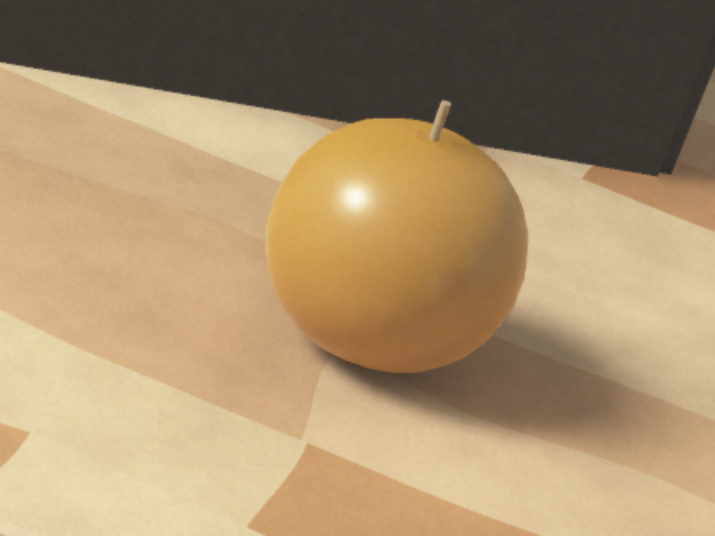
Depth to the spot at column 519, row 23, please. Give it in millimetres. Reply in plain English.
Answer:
Close to 712 millimeters.
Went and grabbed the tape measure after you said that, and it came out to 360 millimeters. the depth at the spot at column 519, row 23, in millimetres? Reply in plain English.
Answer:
It's 360 millimeters, as stated.
